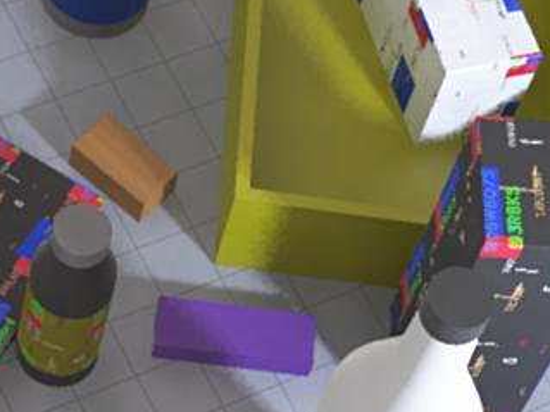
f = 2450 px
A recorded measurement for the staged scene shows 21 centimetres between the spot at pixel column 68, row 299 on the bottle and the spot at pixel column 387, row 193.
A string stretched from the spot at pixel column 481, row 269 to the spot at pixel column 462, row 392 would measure 9 centimetres.
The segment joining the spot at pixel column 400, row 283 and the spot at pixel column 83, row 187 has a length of 15 centimetres.
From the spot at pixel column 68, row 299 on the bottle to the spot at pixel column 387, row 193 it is 21 centimetres.
